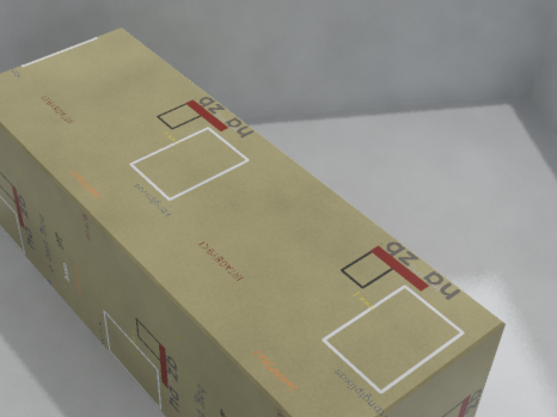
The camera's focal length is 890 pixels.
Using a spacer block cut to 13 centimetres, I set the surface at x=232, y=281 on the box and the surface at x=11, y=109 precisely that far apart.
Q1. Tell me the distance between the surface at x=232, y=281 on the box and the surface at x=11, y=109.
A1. A straight line from the surface at x=232, y=281 on the box to the surface at x=11, y=109 would be 13 centimetres long.

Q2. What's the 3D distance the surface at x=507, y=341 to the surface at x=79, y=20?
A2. The 3D distance between the surface at x=507, y=341 and the surface at x=79, y=20 comes to 24.9 centimetres.

